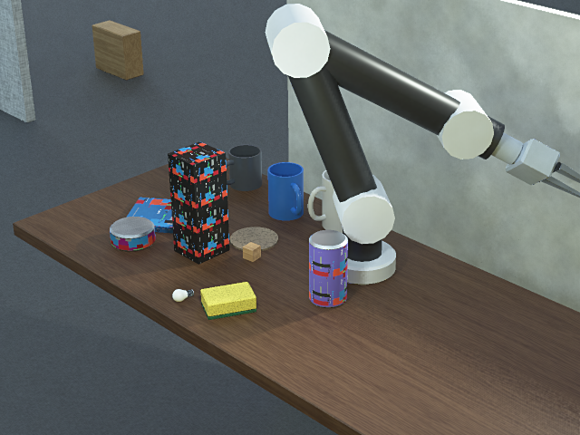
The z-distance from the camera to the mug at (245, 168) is 2.3 m.
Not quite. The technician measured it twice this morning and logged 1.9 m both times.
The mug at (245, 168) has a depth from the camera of 1.9 m.
